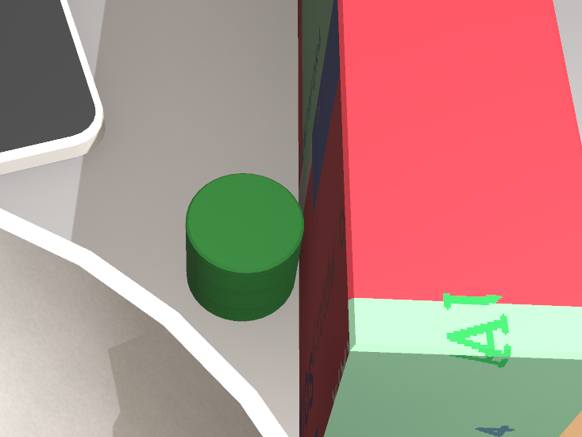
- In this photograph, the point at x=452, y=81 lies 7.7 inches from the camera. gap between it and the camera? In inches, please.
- 7.7 inches.
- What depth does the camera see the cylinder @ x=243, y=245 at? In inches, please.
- Roughly 9.9 inches.
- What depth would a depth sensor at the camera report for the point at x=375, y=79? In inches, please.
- Roughly 7.6 inches.
